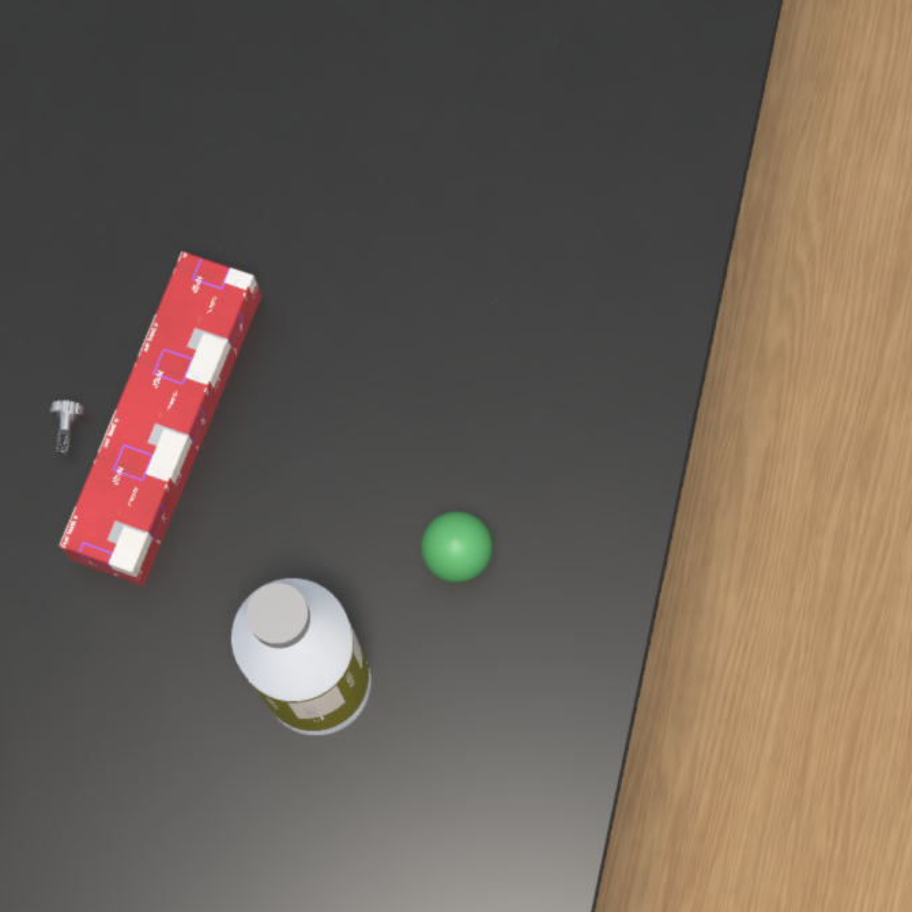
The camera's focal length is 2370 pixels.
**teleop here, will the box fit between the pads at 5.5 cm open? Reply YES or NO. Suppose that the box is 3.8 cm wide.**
YES.

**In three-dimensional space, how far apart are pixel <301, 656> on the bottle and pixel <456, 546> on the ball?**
Around 11.8 cm.

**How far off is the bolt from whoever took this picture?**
Around 100.7 cm.

